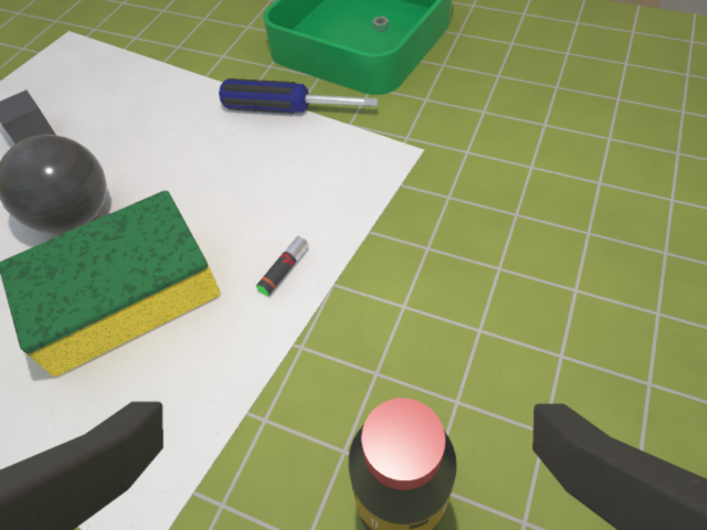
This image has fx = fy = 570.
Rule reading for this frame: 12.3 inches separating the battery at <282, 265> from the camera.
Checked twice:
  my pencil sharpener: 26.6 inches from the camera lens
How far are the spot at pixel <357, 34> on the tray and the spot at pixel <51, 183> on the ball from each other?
10.1 inches
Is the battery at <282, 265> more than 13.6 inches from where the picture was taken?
No
